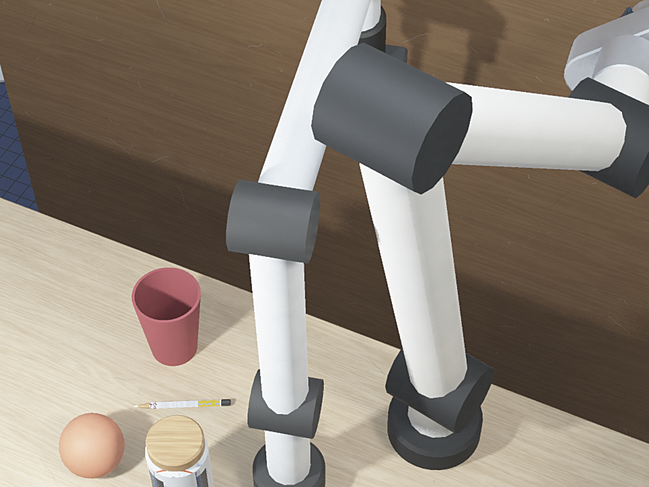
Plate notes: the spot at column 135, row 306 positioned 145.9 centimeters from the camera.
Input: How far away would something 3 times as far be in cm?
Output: 437.7 centimeters
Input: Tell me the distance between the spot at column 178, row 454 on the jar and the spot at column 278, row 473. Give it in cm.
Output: 11.8 centimeters
